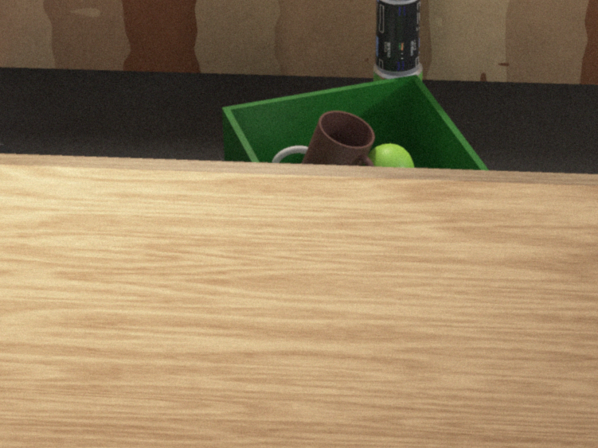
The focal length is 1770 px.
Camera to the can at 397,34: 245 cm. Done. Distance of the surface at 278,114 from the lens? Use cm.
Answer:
242 cm.
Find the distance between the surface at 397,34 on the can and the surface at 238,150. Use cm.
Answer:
I get 29 cm.
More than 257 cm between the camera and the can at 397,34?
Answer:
No.
